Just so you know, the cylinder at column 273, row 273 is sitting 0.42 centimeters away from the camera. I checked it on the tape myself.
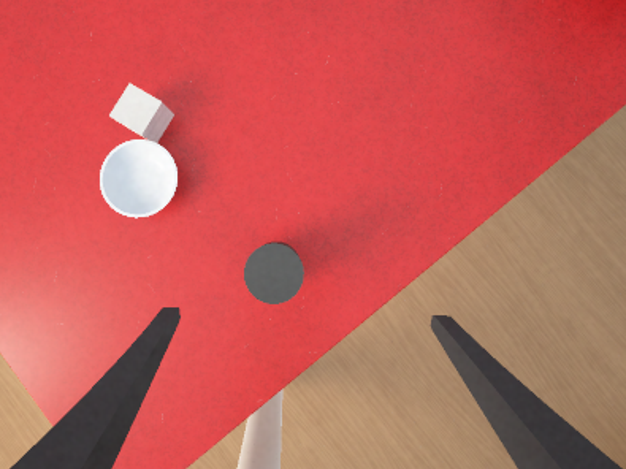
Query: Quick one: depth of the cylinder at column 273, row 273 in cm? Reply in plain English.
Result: About 29.6 centimeters, going by the photo. Is 0.42 centimeters a typo?
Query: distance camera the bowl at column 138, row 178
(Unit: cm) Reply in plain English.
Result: The camera is 35.5 centimeters from the bowl at column 138, row 178.
